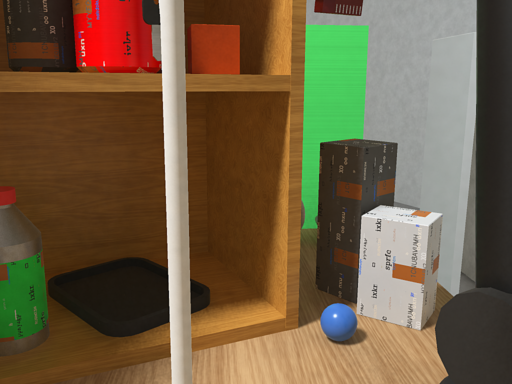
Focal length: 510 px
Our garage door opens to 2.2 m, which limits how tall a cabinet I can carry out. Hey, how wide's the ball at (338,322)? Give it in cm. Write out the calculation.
Depth: about 54.5 cm
Edge pixels: (320, 322), (357, 322)
Size in pixels = 357 - 320 = 37 px
True size = depth * size in pixels / focal length = 54.5 * 37 / 510 = 4.0 cm
